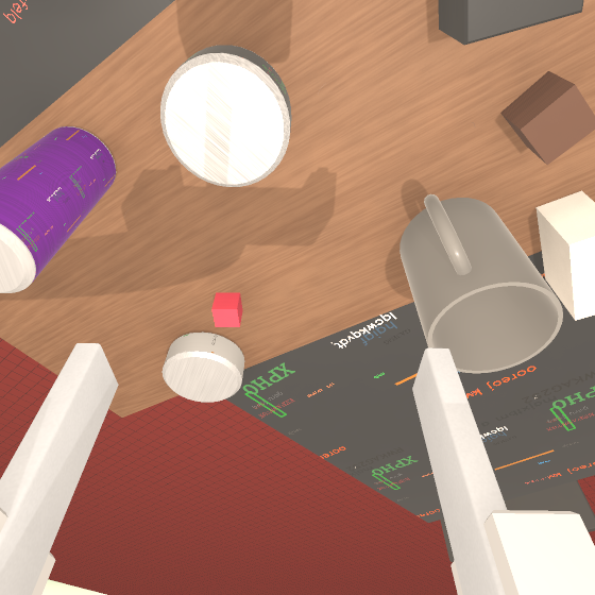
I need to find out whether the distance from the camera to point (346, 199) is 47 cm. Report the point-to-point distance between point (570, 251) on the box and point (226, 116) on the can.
It comes to 25.9 cm.
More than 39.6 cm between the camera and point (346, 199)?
No.
